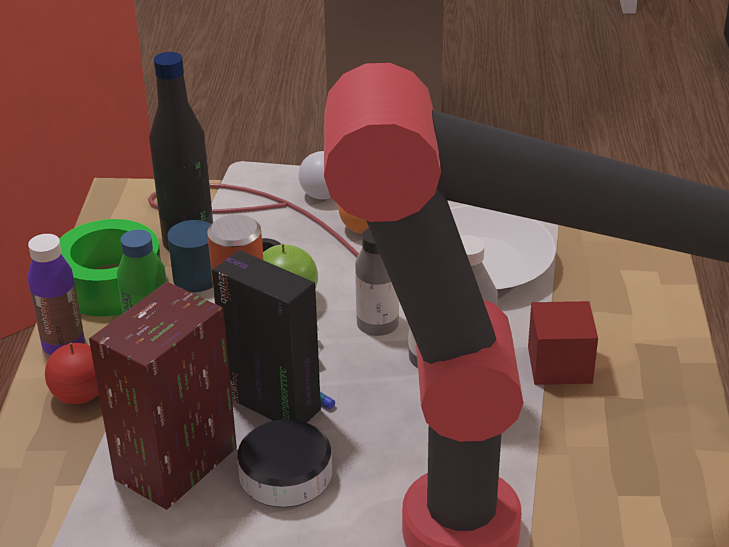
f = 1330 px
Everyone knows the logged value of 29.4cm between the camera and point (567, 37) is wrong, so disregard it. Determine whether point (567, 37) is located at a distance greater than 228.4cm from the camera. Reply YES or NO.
YES.
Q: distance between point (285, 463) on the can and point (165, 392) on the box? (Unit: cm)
Approximately 13.4cm.
